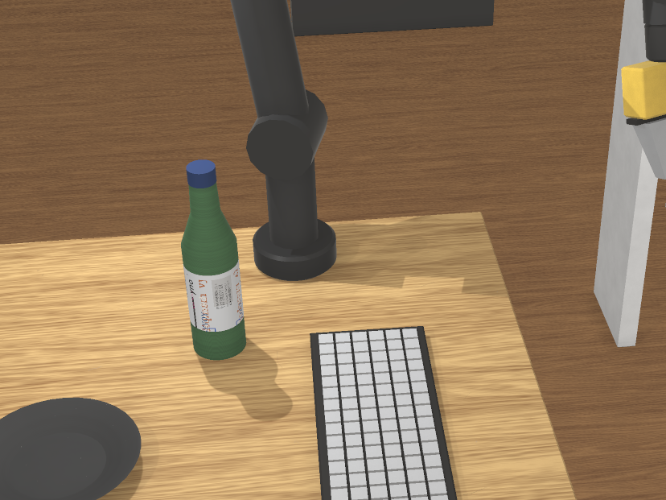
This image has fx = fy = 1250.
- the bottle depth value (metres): 1.33
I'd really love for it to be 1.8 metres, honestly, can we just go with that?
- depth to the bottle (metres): 1.33
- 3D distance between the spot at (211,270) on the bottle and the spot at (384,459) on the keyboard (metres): 0.28
